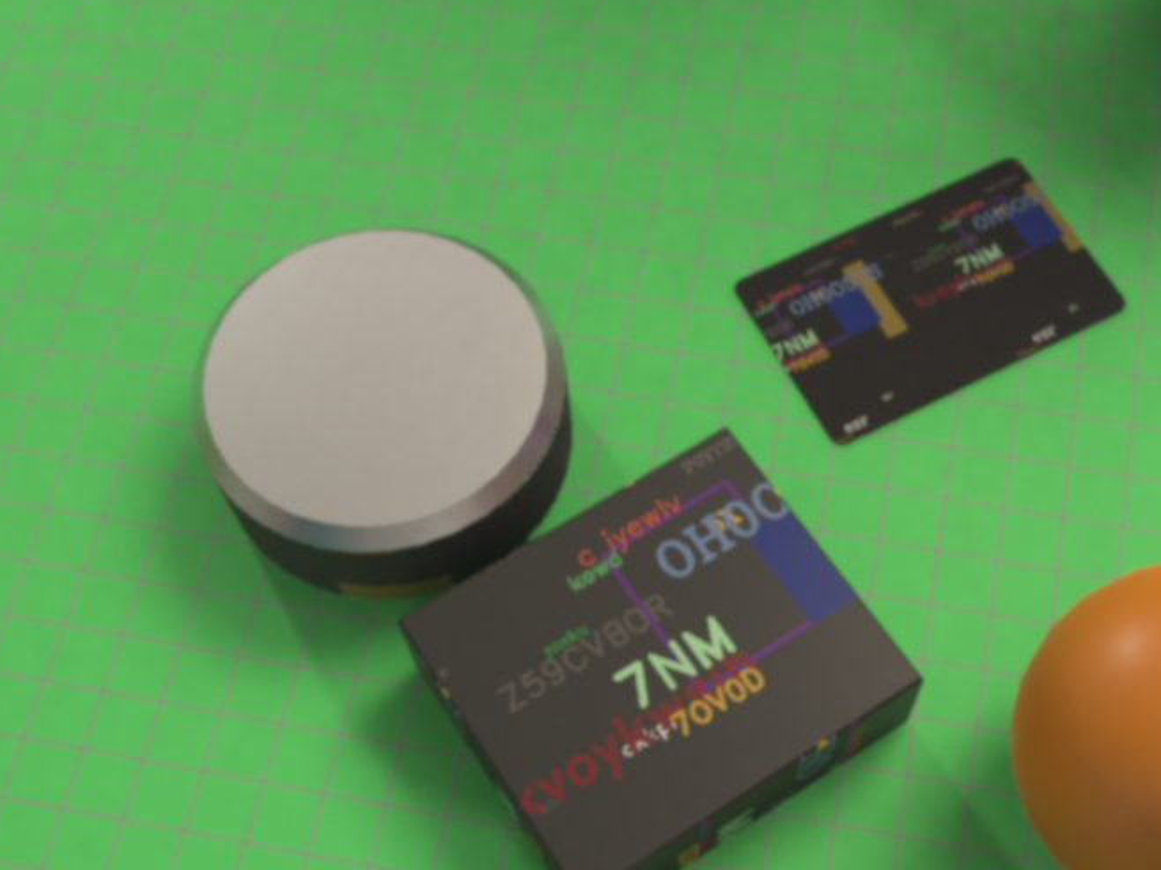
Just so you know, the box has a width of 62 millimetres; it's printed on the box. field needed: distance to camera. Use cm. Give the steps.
Real size = 6.2 cm (your figure)
Edges: (490, 777), (829, 557)
Apparent size = √((829 − 490)² + (777 − 557)²) = 404 px
Focal length ≈ 1620 px
Depth = focal length × real size / apparent size = 1620 × 6.2 / 404 = 24.9 cm
